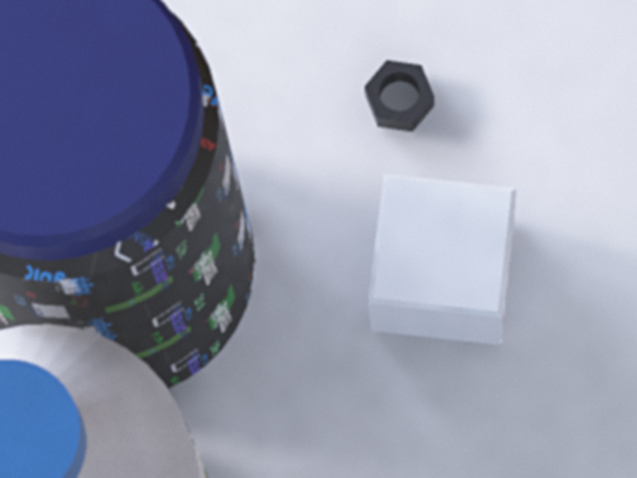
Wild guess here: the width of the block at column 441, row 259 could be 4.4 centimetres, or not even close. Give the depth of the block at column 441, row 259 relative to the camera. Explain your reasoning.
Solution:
Actual size ≈ 3.3 cm
Opposite edges: (375, 251), (509, 266)
Size in pixels = √((509 - 375)² + (266 - 251)²) = 135 px
Focal length ≈ 3250 px
Depth = focal length × actual size / size in pixels = 3250 × 3.3 / 135 = 79.4 cm
